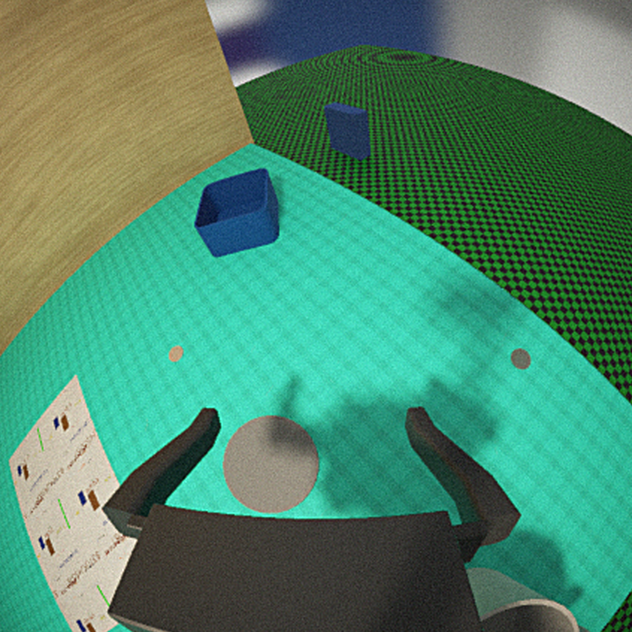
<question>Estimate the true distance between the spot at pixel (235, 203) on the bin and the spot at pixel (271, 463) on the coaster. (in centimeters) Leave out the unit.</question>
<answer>36</answer>
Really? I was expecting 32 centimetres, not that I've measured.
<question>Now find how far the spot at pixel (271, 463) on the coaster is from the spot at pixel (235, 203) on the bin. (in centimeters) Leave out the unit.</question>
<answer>36</answer>
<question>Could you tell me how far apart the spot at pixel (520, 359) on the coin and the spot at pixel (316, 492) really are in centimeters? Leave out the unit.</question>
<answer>22</answer>
